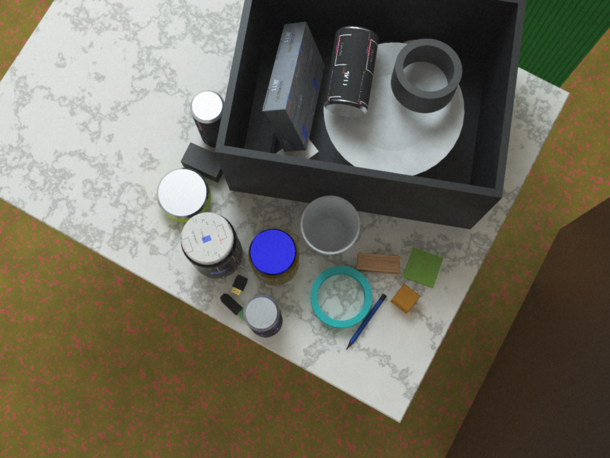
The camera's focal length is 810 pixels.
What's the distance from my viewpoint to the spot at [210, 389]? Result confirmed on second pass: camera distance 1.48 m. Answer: 1.48 m
